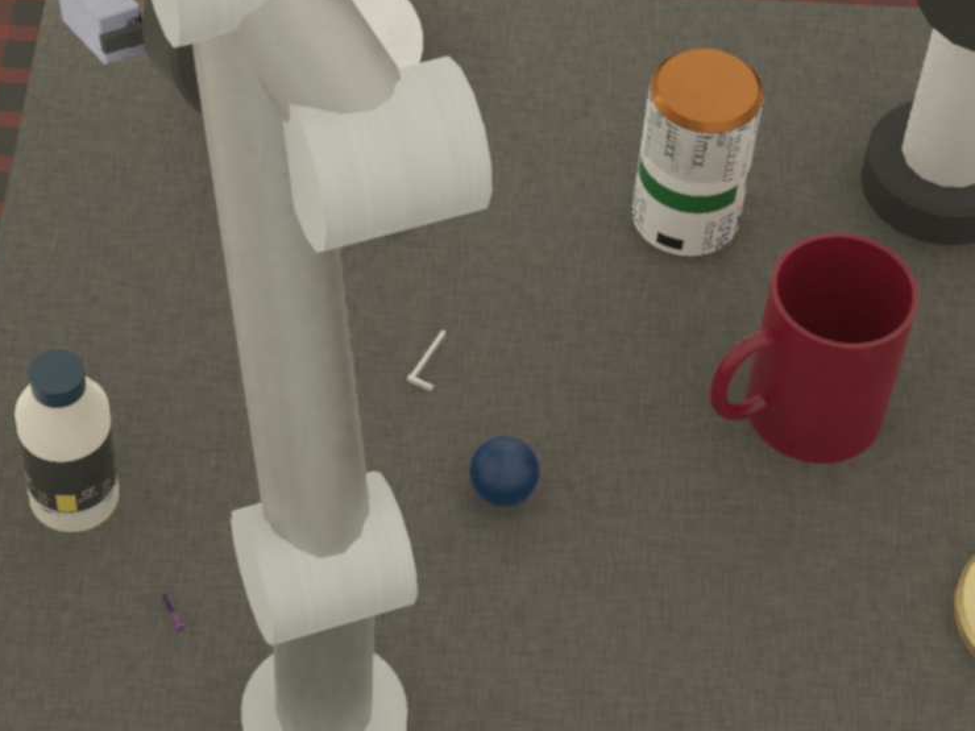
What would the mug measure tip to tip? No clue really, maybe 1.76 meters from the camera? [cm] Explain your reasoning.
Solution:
Depth ≈ 145.7 cm
Endpoints: (772, 446), (885, 247)
Size in pixels = √((885 - 772)² + (446 - 247)²) = 229 px
Focal length ≈ 2570 px
Physical size = depth · size in pixels / focal length = 145.7 · 229 / 2570 = 13.0 cm
